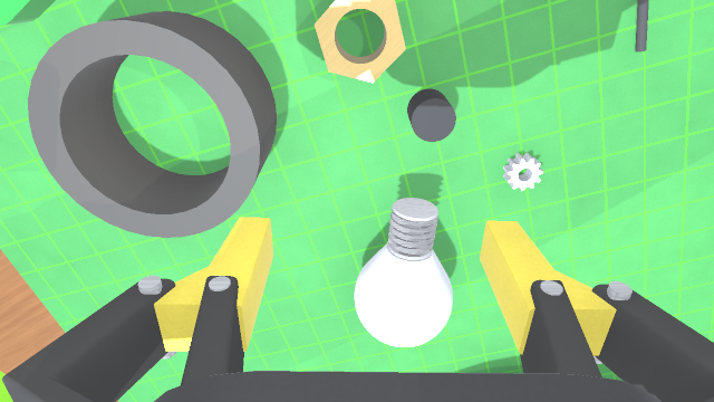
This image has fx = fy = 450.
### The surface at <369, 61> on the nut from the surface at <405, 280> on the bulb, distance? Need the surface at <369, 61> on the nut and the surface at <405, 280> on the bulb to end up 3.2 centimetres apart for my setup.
11.4 centimetres

